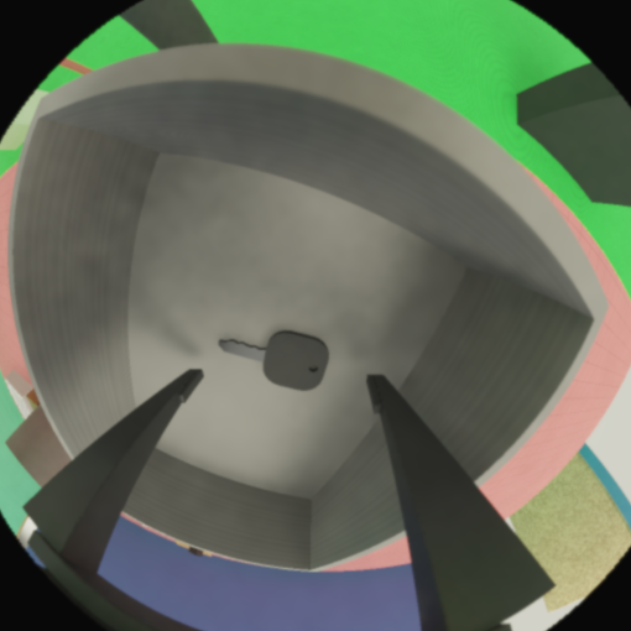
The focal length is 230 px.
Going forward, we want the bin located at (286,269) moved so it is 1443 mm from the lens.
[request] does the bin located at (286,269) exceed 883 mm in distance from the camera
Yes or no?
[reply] no
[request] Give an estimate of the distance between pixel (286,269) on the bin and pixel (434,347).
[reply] 70 mm
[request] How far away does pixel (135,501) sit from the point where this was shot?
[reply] 86 mm
